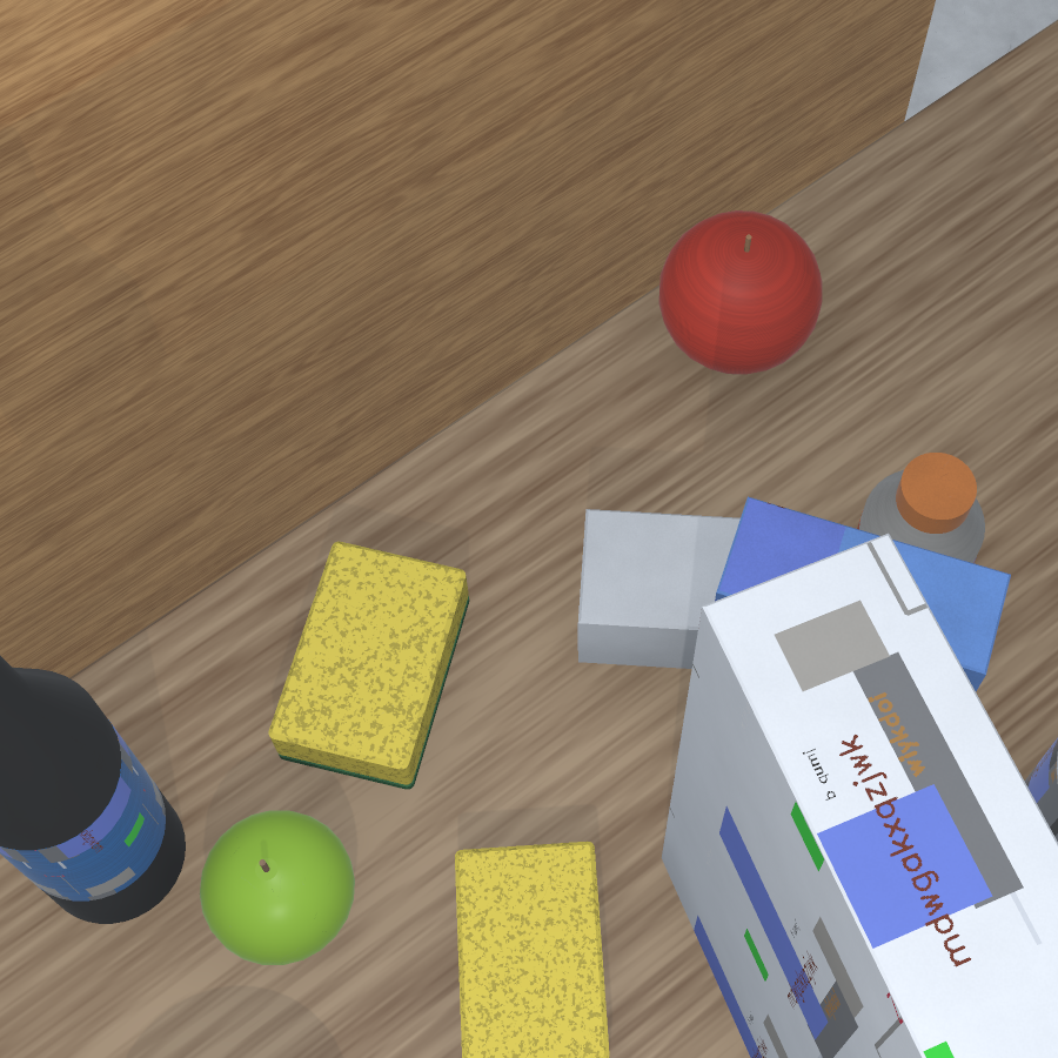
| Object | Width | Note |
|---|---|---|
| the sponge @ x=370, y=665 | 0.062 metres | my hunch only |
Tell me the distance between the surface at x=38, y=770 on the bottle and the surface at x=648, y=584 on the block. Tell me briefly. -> ~0.266 metres
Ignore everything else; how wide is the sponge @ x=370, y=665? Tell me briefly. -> Something like 0.064 metres.
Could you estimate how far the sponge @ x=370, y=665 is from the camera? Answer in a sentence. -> I'd say 0.742 metres.
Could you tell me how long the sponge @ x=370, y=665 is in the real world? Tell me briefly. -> Roughly 0.097 metres.
